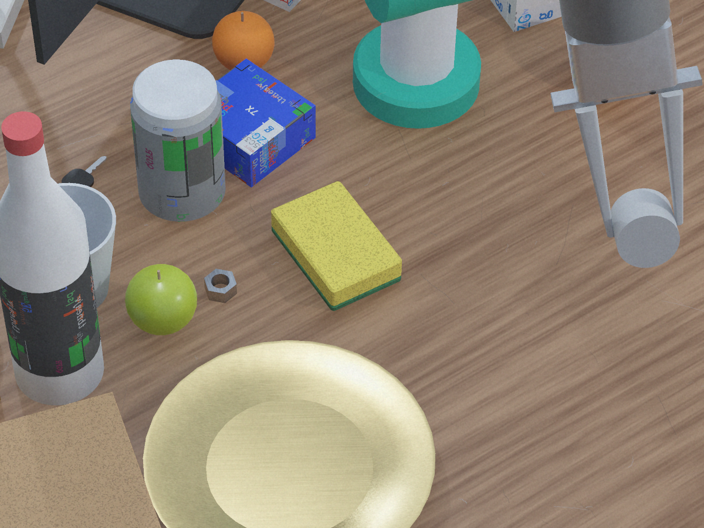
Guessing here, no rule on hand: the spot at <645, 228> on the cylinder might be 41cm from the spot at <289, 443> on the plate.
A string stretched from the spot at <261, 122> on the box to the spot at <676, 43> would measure 43cm.
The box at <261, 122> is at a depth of 194cm.
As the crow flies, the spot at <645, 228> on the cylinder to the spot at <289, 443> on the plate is 38cm.
